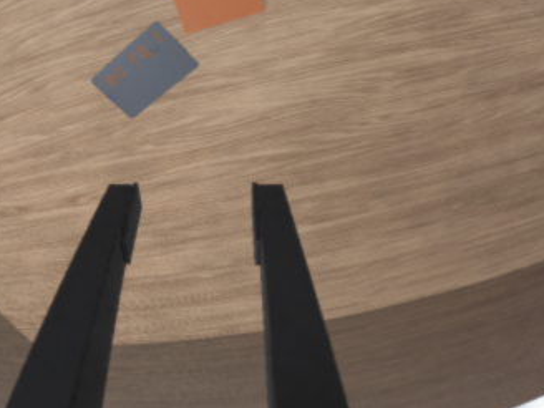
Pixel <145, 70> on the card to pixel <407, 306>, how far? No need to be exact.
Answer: 75 inches.
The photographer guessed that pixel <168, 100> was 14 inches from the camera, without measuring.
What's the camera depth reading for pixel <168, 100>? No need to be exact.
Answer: 15 inches.
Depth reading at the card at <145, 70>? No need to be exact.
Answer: 14 inches.
